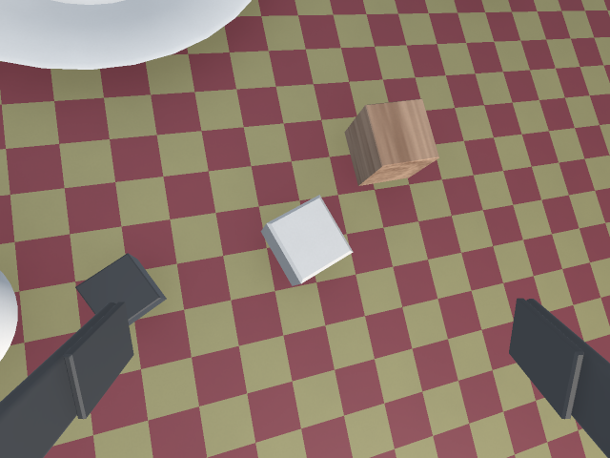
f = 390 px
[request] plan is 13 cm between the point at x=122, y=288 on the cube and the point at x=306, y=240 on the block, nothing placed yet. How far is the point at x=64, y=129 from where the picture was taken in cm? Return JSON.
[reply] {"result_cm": 17.5}
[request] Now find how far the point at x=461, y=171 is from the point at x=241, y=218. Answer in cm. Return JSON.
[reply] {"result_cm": 12.7}
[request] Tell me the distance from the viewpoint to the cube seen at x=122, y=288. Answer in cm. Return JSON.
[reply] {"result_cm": 14.8}
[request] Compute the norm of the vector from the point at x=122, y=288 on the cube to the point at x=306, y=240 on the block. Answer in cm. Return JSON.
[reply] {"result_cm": 7.5}
